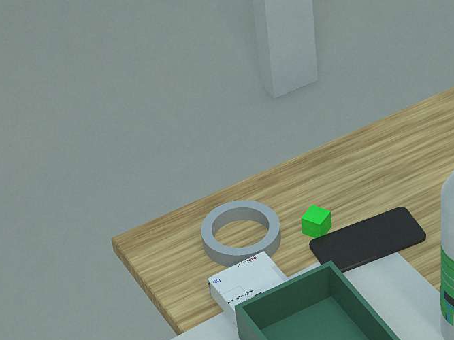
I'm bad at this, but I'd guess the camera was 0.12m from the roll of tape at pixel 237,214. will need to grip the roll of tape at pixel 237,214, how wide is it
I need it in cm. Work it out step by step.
Distance ≈ 199.2 cm
Opposite edges: (202, 240), (279, 222)
Apparent size = √((279 - 202)² + (240 - 222)²) = 79 px
Focal length ≈ 1520 px
Physical size = distance × apparent size / focal length = 199.2 × 79 / 1520 = 10.4 cm
